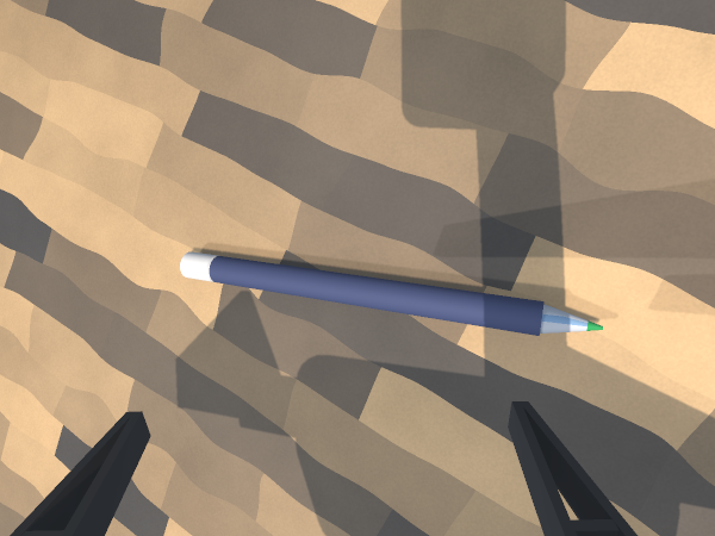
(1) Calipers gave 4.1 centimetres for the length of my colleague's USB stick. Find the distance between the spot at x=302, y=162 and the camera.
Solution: About 15.6 centimetres
